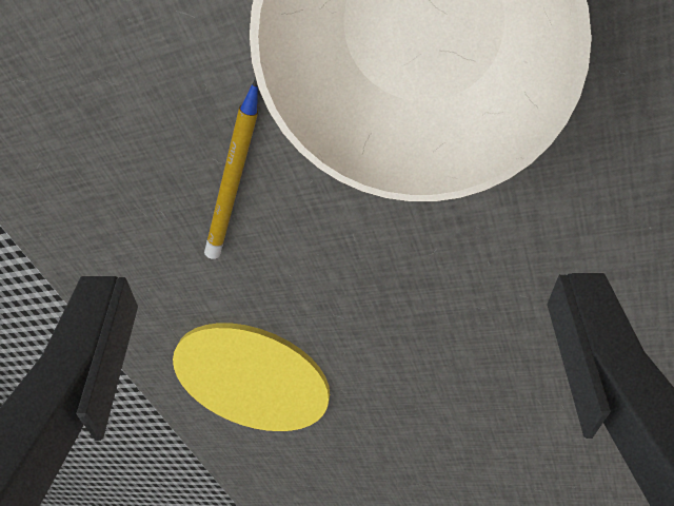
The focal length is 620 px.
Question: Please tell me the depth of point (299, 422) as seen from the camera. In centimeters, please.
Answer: approximately 40.6 cm

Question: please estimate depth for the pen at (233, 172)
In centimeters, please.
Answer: approximately 27.7 cm

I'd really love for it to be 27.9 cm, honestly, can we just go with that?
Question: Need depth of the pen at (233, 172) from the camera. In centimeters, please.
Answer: approximately 27.7 cm

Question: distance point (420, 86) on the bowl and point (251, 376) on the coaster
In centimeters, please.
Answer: approximately 22.2 cm

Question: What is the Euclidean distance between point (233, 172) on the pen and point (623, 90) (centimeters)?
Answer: approximately 16 cm

